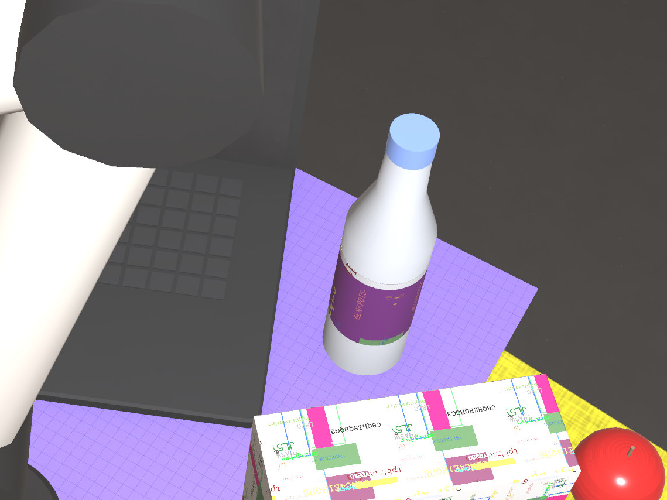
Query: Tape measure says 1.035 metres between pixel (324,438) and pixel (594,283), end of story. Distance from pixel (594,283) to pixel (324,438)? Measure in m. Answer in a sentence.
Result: That's given as 1.035 metres.
